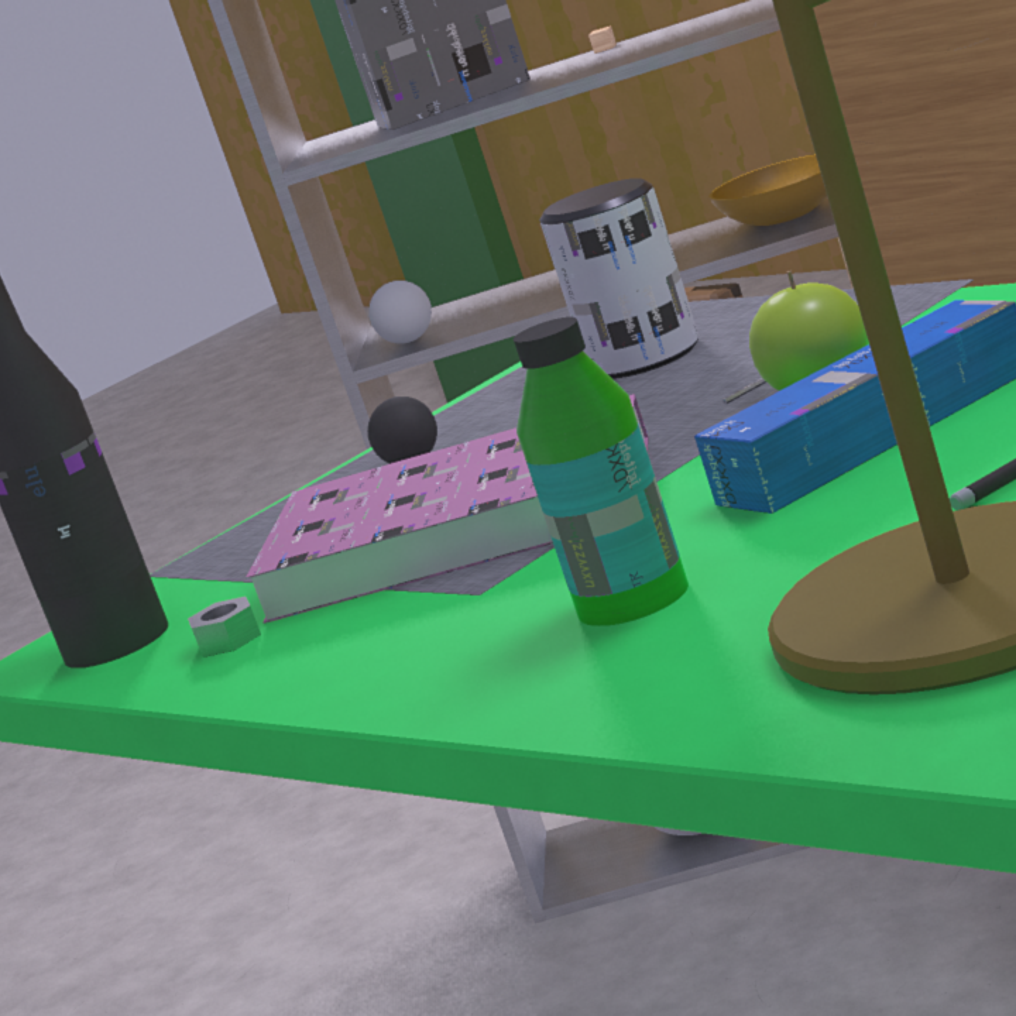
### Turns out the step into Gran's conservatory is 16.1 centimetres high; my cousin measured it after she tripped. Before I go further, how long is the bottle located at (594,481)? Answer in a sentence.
The true length of the bottle located at (594,481), not its pixel size, is 14.1 centimetres.

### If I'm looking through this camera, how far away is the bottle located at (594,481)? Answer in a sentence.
The scene depth at the bottle located at (594,481) is 102.5 centimetres.

